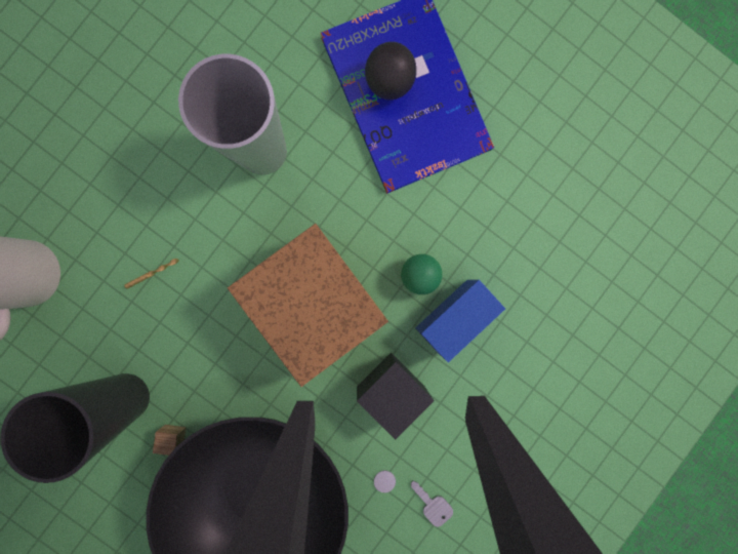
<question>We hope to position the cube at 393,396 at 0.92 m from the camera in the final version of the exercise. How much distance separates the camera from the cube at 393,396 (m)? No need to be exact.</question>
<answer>0.36 m</answer>
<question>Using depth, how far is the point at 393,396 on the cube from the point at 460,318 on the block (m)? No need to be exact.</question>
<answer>0.09 m</answer>
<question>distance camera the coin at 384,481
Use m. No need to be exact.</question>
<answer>0.4 m</answer>
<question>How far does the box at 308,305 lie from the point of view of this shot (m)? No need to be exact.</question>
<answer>0.33 m</answer>
